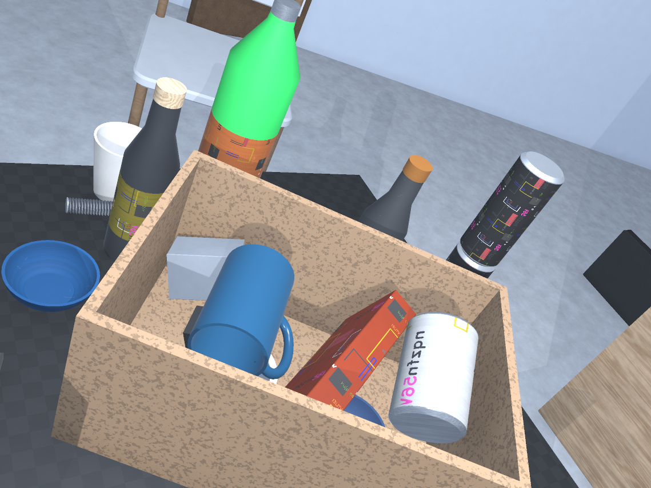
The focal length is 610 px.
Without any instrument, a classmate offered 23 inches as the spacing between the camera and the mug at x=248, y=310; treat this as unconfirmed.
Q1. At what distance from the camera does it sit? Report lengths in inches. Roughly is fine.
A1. Approximately 20 inches.

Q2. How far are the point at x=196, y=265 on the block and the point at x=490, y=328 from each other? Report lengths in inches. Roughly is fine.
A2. roughly 13 inches

